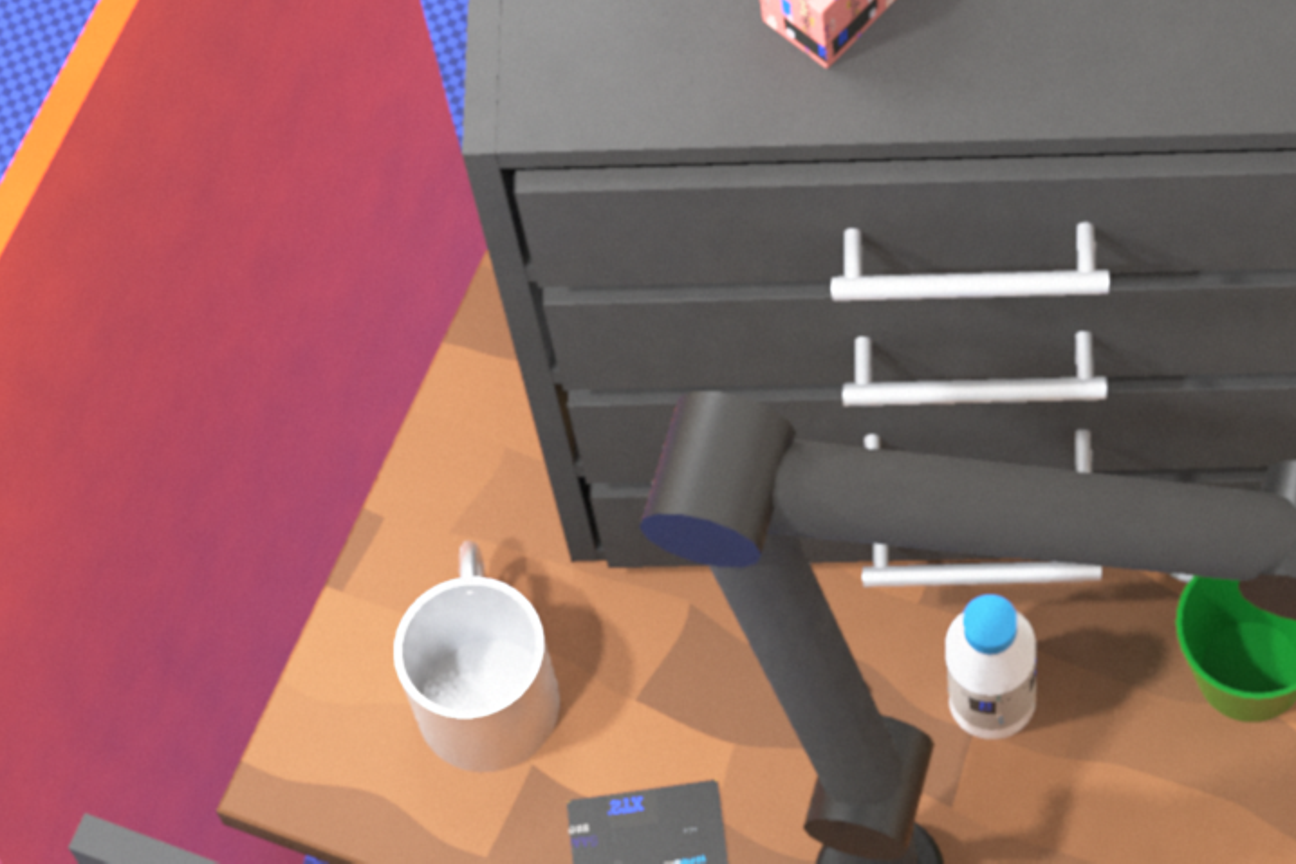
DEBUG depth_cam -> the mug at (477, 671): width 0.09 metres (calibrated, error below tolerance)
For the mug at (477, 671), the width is 0.09 metres.
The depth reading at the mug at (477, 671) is 2.67 metres.
